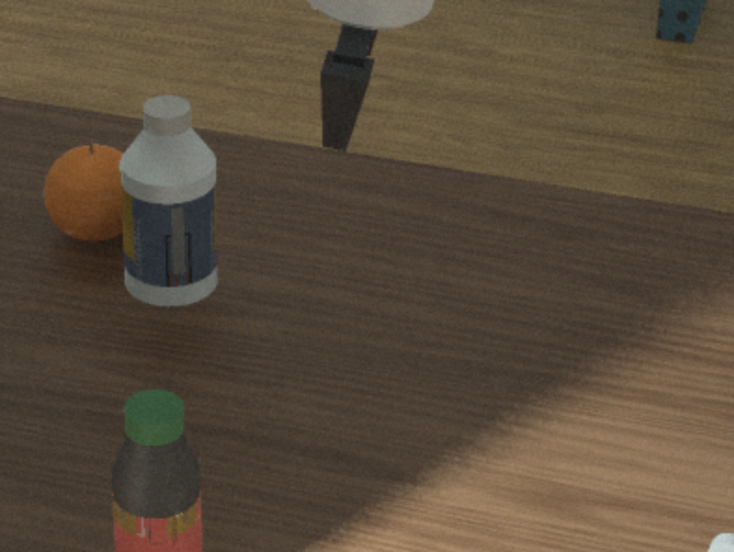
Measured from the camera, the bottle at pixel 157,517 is 111 centimetres away.
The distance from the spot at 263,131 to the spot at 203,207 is 169 centimetres.
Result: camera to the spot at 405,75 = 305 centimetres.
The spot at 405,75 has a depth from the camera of 305 centimetres.
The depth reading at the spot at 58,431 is 123 centimetres.
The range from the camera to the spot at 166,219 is 130 centimetres.
